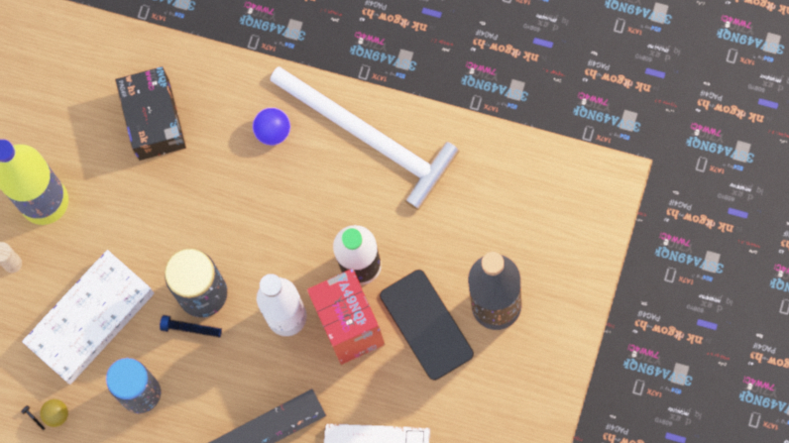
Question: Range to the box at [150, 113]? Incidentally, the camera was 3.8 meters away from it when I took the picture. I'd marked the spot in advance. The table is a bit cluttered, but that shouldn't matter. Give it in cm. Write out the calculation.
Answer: Depth ≈ 380.0 cm (your figure)
Answer: 380.0 cm
